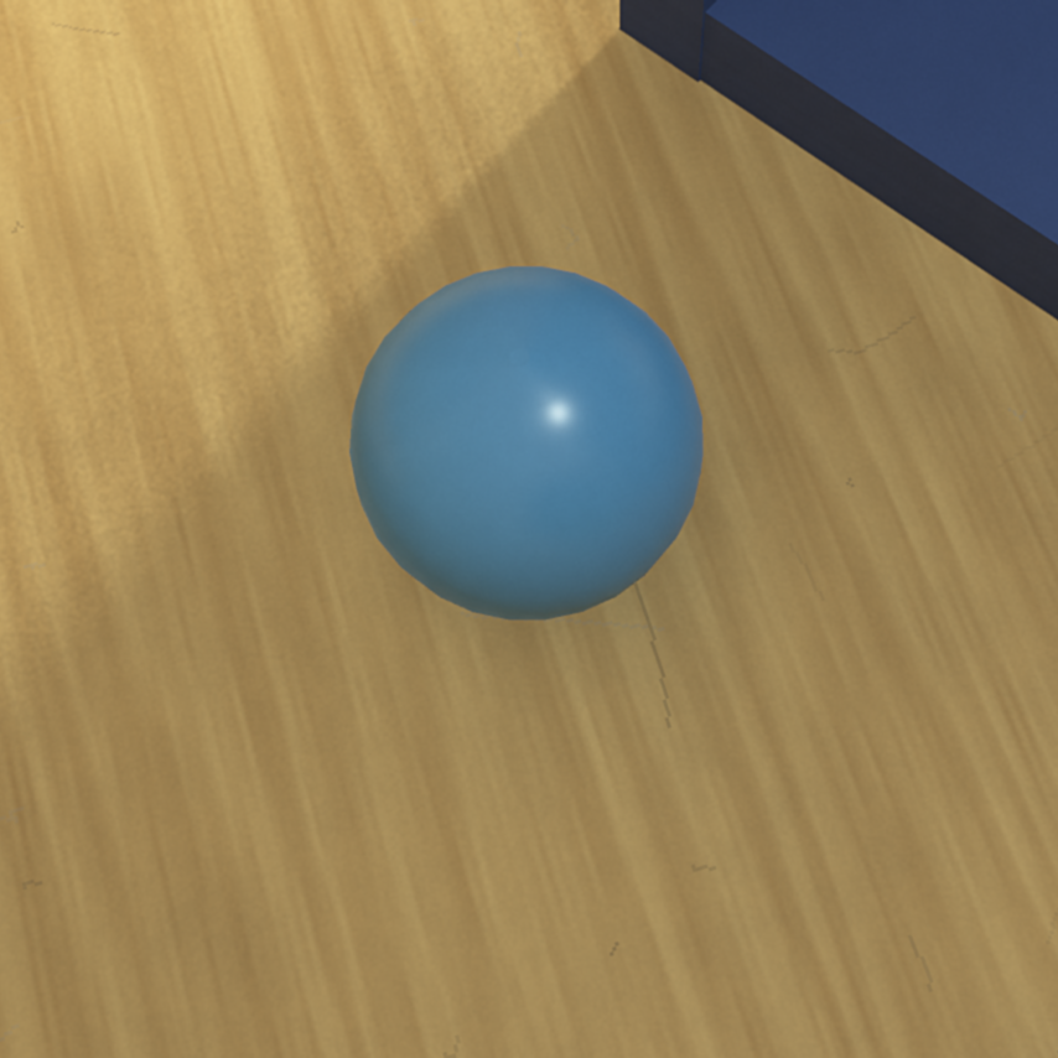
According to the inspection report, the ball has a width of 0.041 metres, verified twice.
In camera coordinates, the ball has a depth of 0.201 metres.
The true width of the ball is 0.041 metres.
